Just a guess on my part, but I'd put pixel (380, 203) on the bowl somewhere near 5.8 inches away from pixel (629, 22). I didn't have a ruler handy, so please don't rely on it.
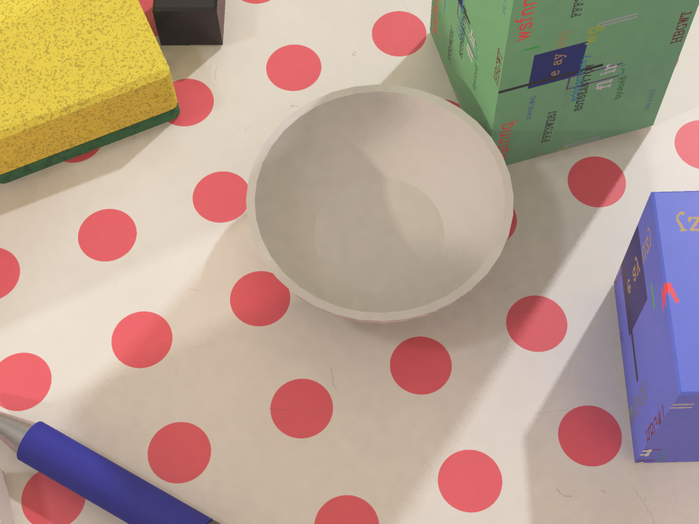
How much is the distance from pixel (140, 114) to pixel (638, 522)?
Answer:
about 9.1 inches
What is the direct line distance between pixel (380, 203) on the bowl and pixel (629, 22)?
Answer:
about 4.4 inches
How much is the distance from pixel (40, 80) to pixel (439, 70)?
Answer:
about 6 inches
